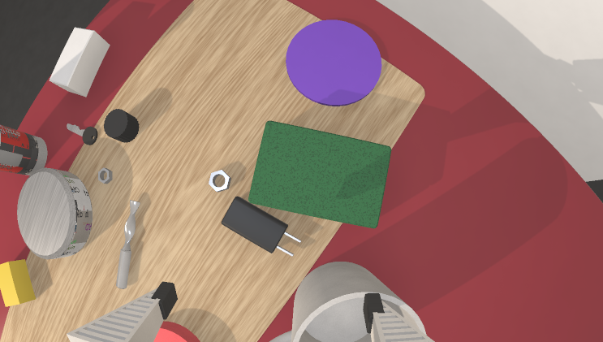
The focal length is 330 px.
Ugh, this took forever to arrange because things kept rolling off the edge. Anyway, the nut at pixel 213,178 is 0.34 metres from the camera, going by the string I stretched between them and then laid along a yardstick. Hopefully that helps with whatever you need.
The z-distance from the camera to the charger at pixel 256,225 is 0.32 metres.
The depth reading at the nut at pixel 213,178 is 0.34 metres.
